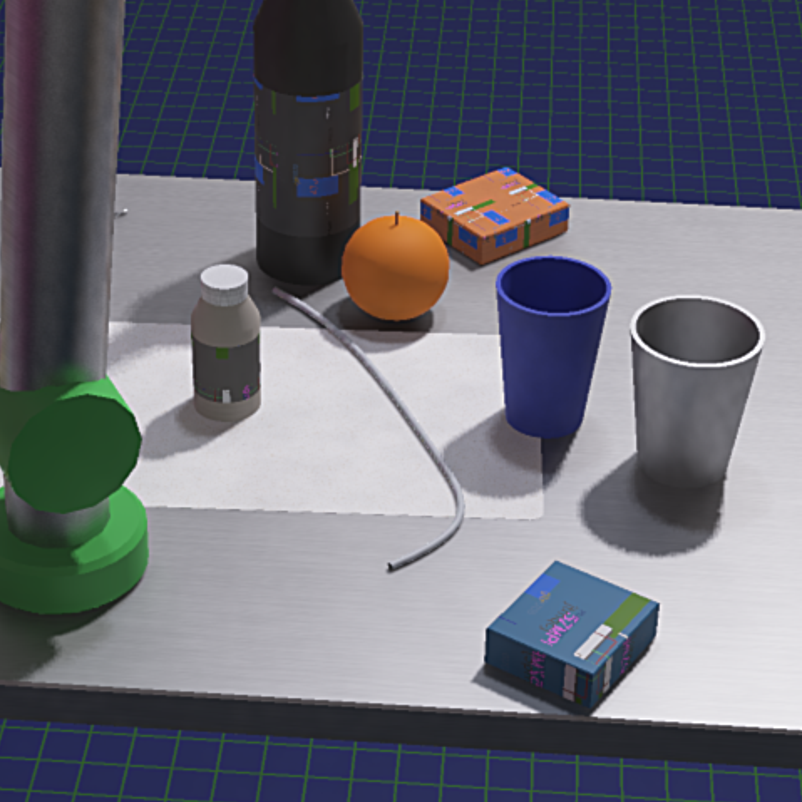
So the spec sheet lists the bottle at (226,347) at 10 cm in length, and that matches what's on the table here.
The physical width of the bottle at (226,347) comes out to 4 cm.
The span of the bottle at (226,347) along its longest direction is 10 cm.
